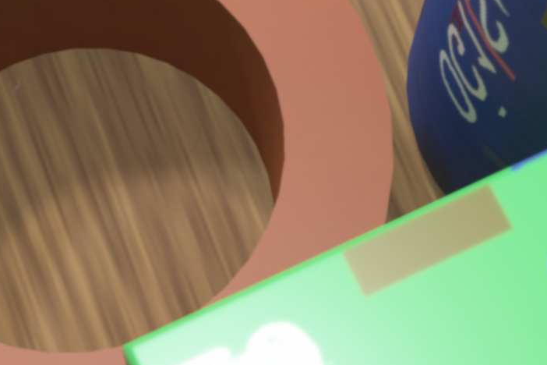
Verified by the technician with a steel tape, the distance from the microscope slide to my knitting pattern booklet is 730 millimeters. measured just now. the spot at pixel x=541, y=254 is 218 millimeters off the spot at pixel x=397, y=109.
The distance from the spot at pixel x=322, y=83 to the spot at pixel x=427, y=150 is 51 millimeters.
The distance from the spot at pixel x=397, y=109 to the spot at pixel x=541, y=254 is 218 millimeters.
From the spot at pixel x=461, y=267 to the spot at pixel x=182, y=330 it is 35 millimeters.
